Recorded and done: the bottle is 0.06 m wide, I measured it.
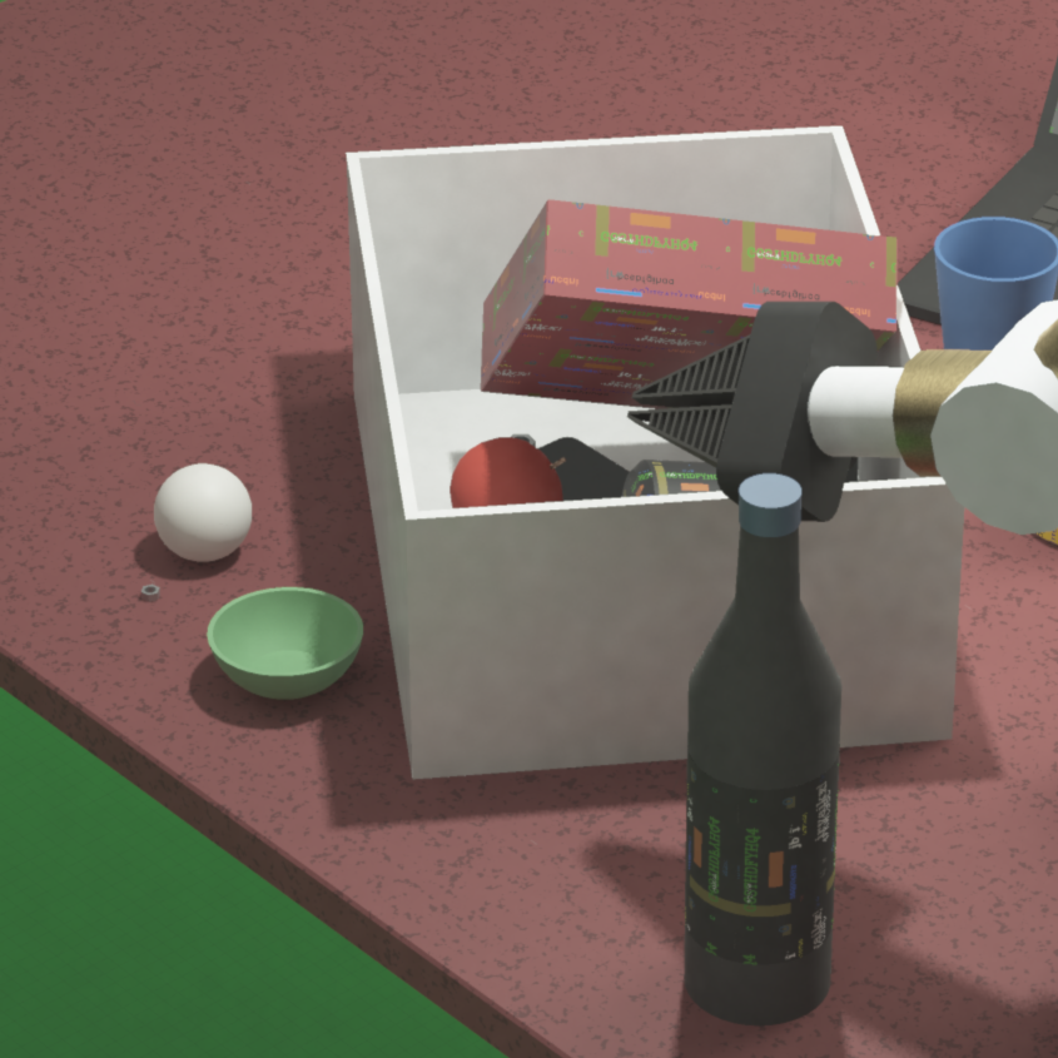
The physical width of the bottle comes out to 0.06 m.
